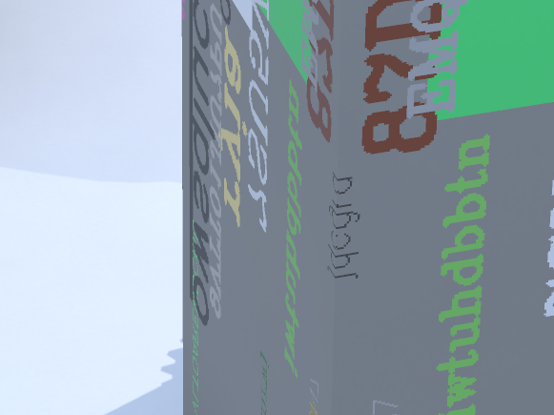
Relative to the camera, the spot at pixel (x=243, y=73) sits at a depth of 49.5 cm.
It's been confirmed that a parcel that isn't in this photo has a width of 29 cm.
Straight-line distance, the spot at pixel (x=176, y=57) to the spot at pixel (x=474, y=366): 21.4 cm.
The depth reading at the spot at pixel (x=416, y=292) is 47.2 cm.
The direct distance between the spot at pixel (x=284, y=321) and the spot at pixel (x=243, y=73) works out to 3.4 cm.
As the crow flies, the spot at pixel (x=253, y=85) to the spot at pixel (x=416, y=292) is 4 cm.
